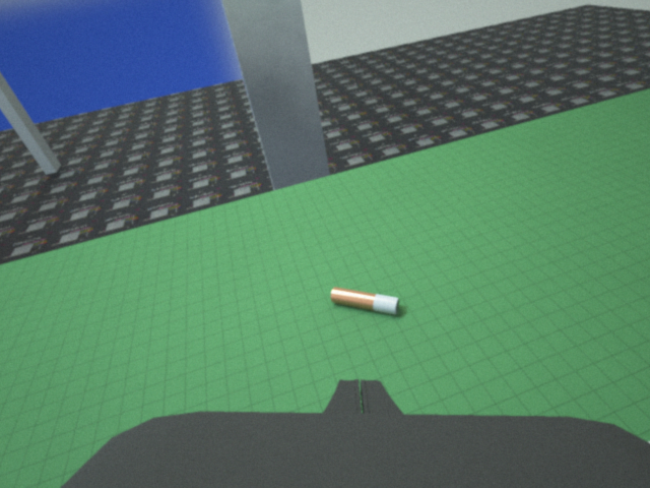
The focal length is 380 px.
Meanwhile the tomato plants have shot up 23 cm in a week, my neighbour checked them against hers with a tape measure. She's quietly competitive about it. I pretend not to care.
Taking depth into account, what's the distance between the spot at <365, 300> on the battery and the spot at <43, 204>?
272.8 cm
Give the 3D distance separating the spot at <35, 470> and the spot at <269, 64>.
142.7 cm
